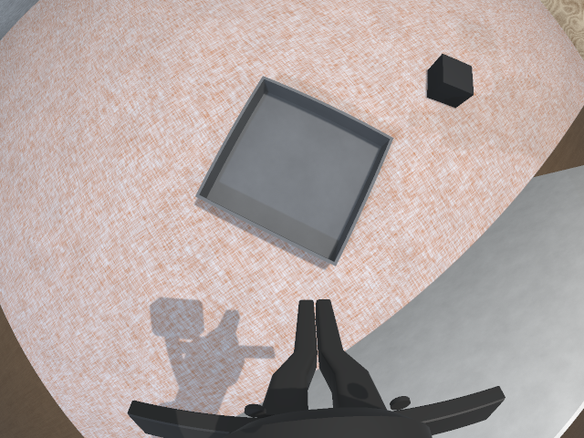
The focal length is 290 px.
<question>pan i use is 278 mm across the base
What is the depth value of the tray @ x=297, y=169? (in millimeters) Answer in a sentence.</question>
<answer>That's 388 mm.</answer>
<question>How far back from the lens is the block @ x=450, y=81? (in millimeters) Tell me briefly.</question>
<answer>347 mm or so.</answer>
